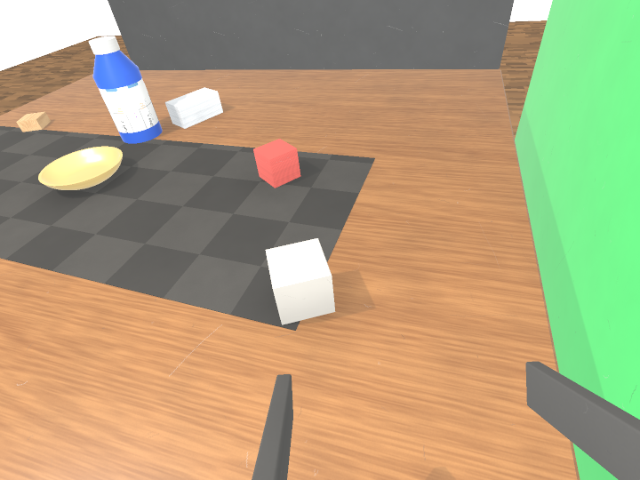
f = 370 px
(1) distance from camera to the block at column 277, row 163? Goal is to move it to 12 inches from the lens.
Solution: About 14.4 inches
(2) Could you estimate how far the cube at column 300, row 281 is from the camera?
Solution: About 8.9 inches
